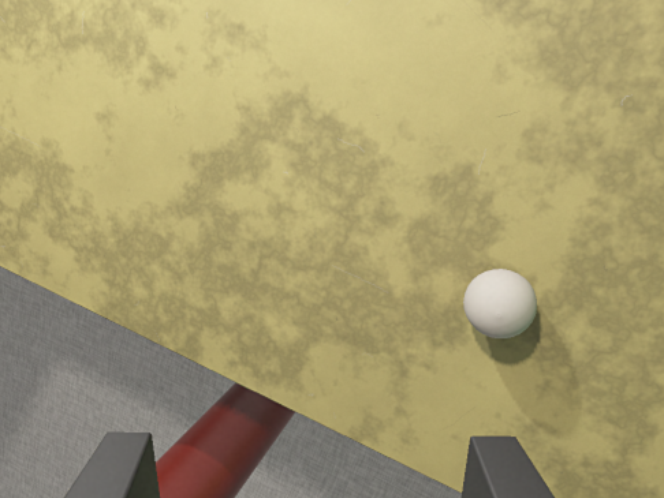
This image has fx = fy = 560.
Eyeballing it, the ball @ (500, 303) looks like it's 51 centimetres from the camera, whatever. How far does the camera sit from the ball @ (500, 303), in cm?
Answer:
Roughly 33.2 centimetres
